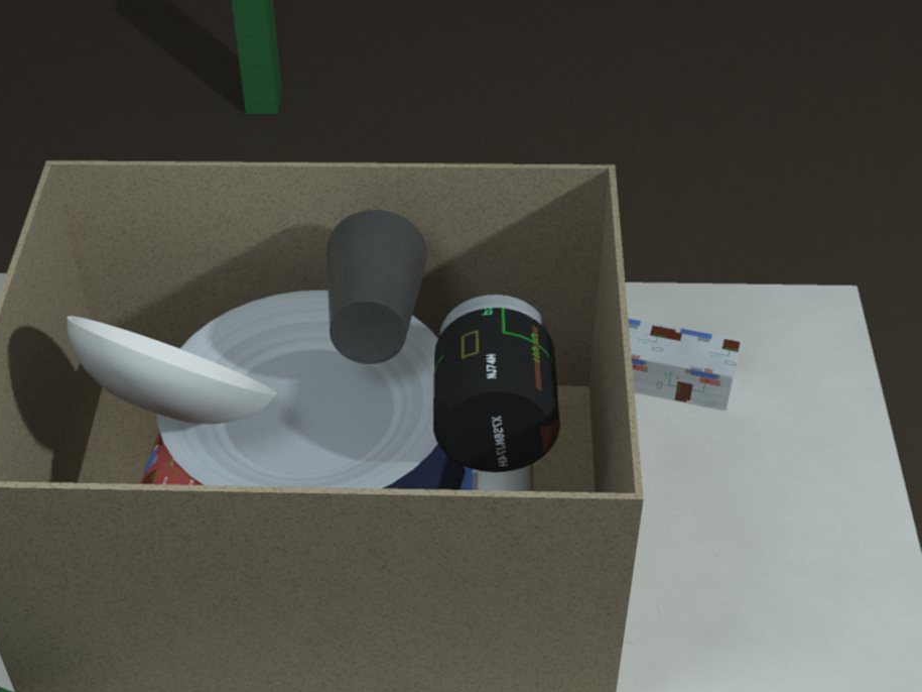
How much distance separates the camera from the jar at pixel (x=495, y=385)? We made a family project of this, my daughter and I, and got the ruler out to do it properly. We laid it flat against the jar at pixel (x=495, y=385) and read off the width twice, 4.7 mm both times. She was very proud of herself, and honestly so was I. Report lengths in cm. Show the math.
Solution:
4.7 mm can't be right, so I'll go by the picture.
Physical size ~ 7.6 cm
Edges: (434, 383), (556, 383)
Size in pixels = 556 - 434 = 122 px
Focal length ~ 1470 px
Distance from the camera = focal length * physical size / size in pixels = 1470 * 7.6 / 122 = 91.6 cm
